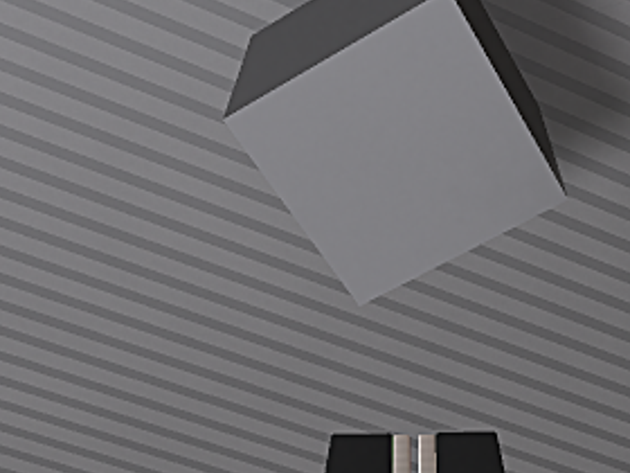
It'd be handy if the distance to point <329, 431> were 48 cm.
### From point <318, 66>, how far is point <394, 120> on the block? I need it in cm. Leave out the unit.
1.8

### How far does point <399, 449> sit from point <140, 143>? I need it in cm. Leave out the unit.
15.3

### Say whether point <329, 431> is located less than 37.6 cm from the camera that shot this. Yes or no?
Yes

